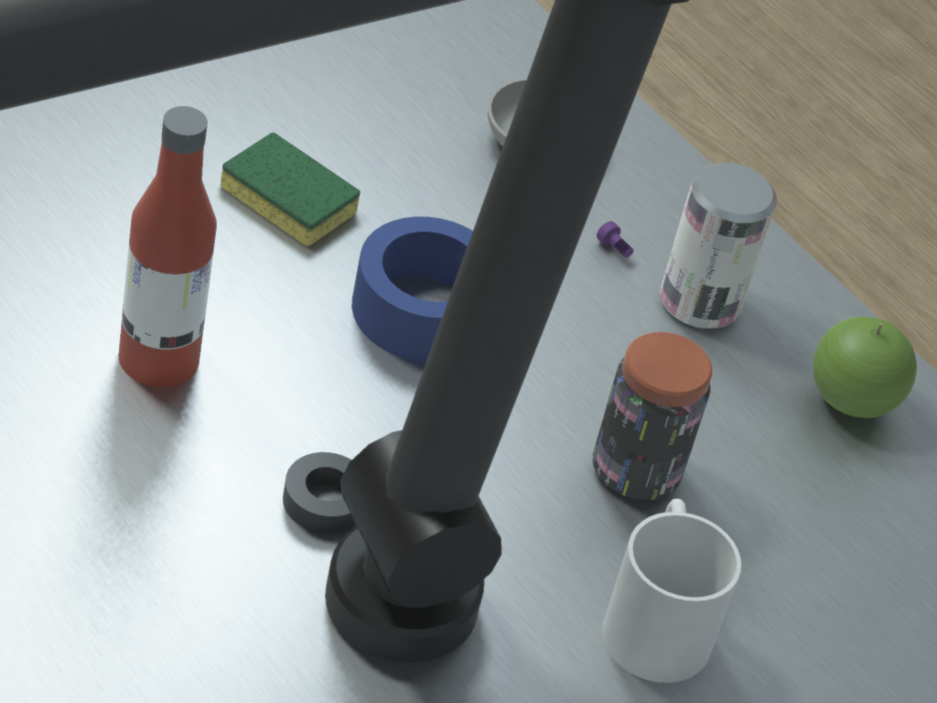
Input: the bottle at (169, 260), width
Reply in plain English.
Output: Maybe 0.06 meters.
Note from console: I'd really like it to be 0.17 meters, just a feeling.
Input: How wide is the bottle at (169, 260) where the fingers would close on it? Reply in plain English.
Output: It measures about 0.06 meters.
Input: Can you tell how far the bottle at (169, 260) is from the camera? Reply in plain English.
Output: Approximately 1.82 meters.
